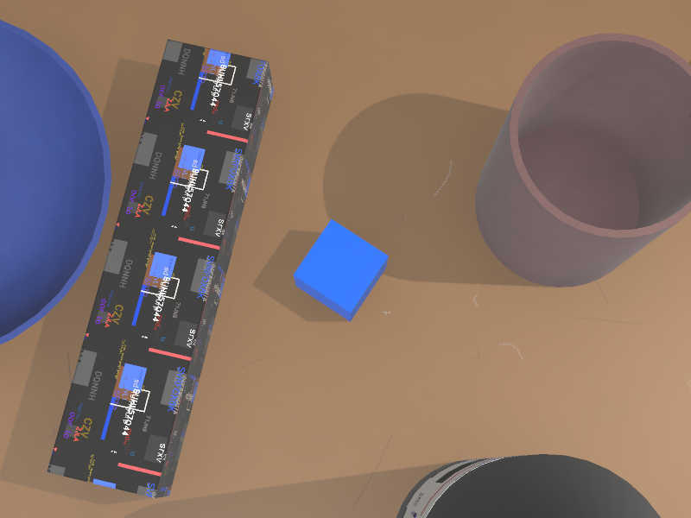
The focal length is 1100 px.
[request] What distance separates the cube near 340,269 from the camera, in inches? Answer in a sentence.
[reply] The distance from the camera to the cube near 340,269 is 19.4 inches.
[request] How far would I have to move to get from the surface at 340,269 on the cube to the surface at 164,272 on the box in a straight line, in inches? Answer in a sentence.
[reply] The vector from the surface at 340,269 on the cube to the surface at 164,272 on the box has a length of 3.1 inches.
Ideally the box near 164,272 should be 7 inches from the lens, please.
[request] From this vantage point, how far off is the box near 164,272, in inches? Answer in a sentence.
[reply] The camera sees the box near 164,272 at a depth of 19 inches.
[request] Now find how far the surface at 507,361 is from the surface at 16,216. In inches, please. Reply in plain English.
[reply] Straight-line distance, the surface at 16,216 to the surface at 507,361: 9.5 inches.
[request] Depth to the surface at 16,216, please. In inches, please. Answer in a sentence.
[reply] In camera coordinates, the surface at 16,216 has a depth of 20.6 inches.
